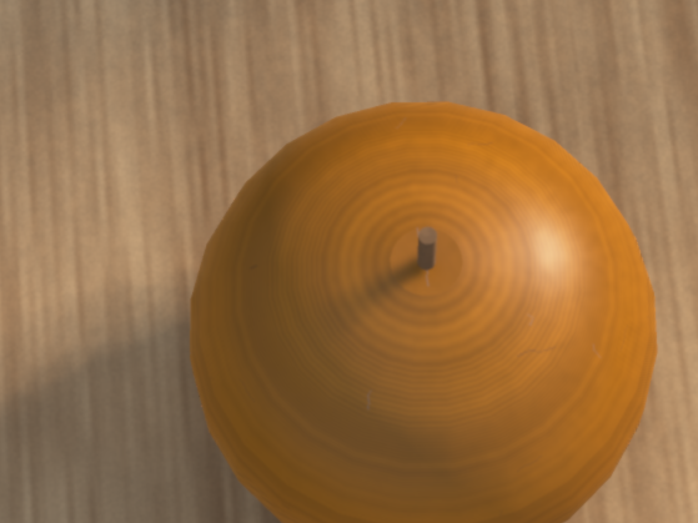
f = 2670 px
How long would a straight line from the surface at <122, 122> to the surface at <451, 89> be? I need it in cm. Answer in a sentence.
They're about 5.5 cm apart.
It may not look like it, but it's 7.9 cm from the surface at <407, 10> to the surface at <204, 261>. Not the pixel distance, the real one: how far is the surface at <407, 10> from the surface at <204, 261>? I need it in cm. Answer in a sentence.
It's 7.9 cm, as stated.
